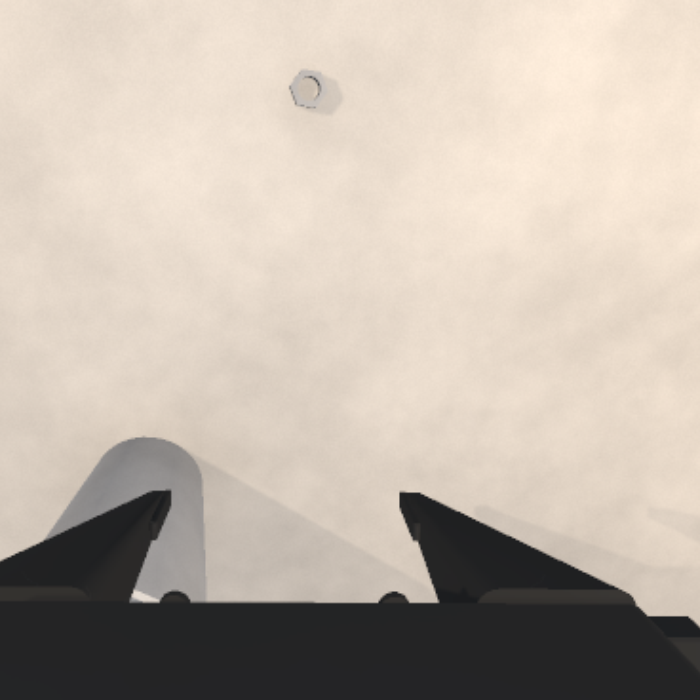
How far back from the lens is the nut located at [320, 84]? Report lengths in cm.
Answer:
21.4
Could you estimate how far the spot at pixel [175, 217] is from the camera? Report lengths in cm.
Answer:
23
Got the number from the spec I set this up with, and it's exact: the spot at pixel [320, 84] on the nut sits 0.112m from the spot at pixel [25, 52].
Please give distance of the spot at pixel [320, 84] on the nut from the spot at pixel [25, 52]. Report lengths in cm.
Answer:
11.2
